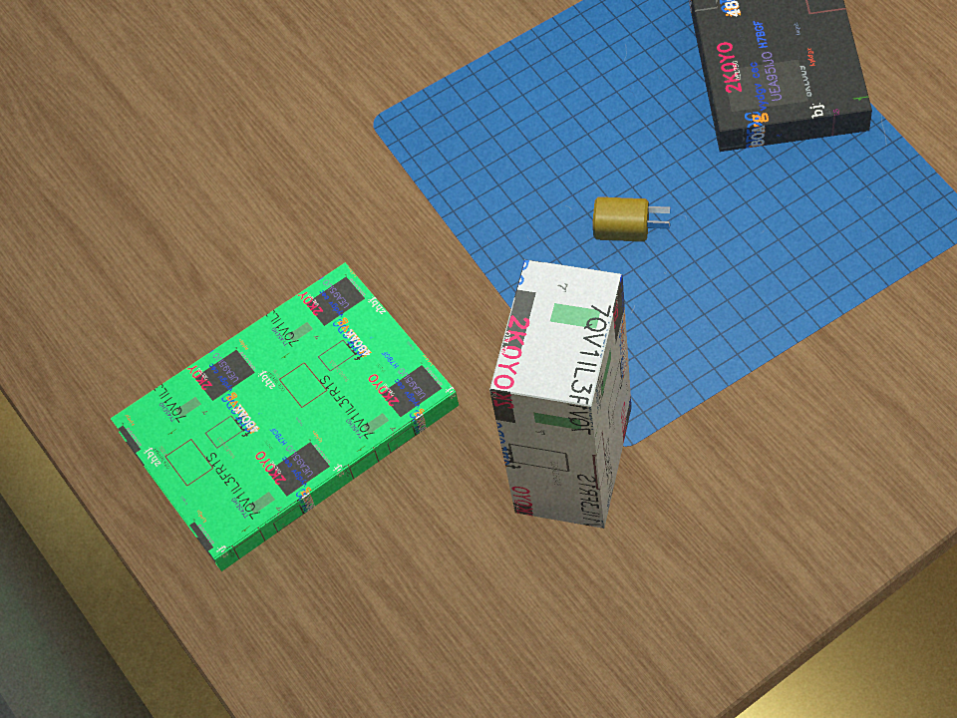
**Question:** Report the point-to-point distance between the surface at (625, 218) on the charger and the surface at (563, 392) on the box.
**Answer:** Approx. 27.4 centimeters.

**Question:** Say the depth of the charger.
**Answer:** Approx. 135.9 centimeters.

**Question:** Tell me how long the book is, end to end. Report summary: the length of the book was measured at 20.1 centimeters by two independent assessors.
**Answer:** 20.1 centimeters.

